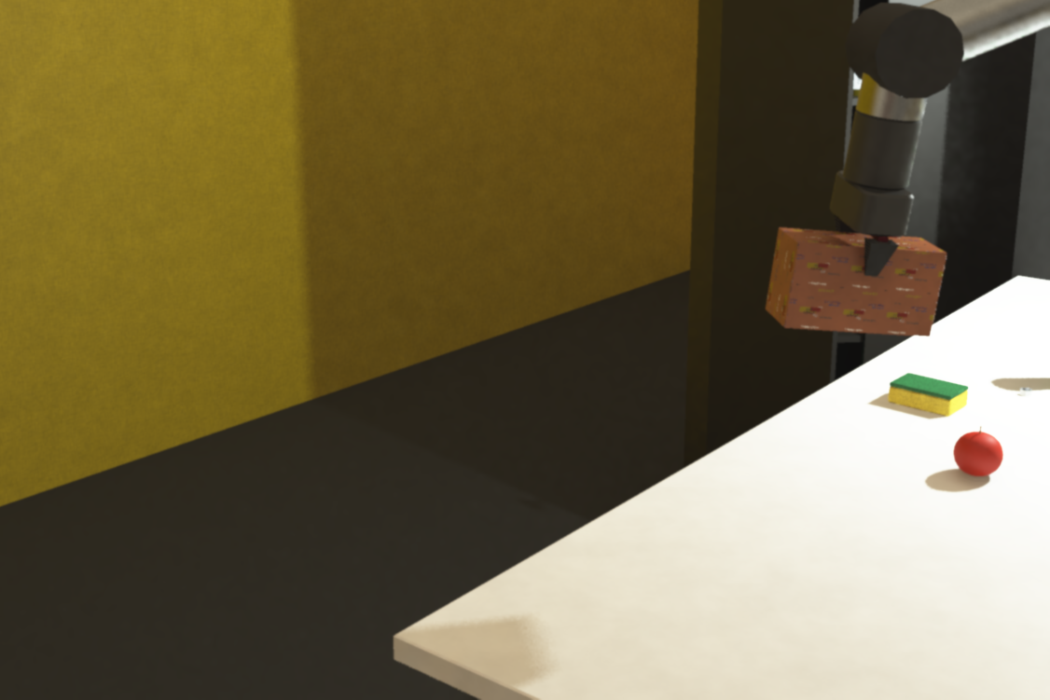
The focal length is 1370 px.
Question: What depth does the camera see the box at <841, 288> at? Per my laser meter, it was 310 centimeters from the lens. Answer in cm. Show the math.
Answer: Depth ≈ 310.0 cm (your figure)
So the depth is 310.0 cm.
